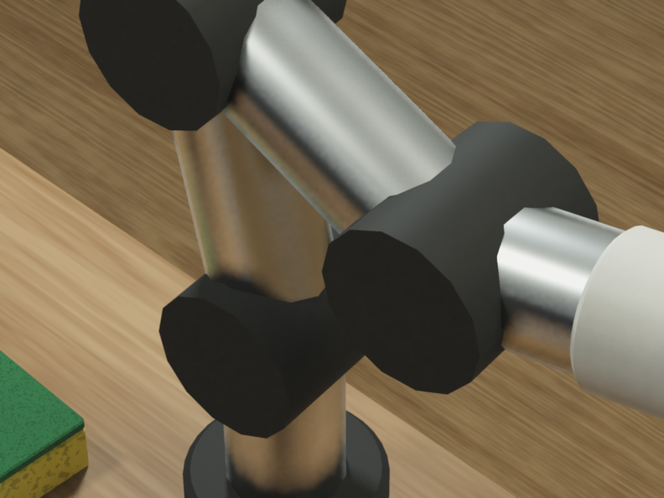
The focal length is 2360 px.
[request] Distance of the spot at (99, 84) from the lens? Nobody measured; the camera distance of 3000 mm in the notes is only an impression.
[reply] 2969 mm
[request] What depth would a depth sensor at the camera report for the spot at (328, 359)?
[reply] 1105 mm
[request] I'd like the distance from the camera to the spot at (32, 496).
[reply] 1231 mm
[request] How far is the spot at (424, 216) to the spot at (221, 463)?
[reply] 303 mm
